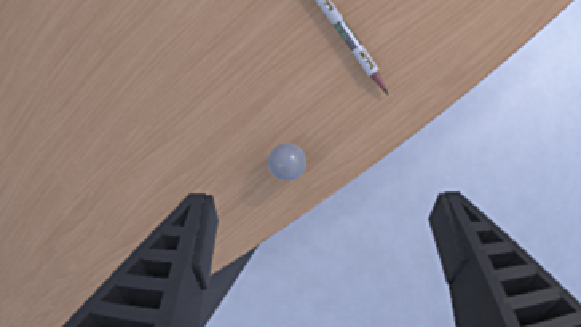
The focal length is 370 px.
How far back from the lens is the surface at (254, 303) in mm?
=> 1355
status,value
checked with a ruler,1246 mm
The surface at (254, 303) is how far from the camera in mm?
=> 1246
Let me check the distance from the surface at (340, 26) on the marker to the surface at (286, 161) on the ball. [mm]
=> 121
